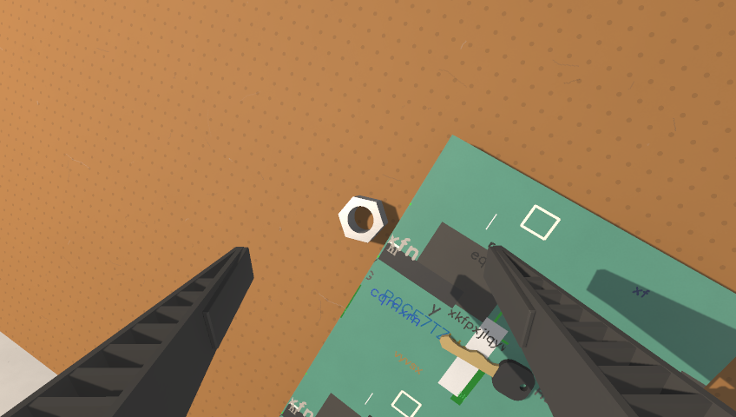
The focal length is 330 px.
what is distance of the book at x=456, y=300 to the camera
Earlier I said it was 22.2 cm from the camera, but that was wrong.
about 18.5 cm
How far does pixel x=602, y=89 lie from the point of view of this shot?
about 17.2 cm
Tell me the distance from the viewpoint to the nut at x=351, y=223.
about 21 cm
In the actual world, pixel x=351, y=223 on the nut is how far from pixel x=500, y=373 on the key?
about 11.8 cm
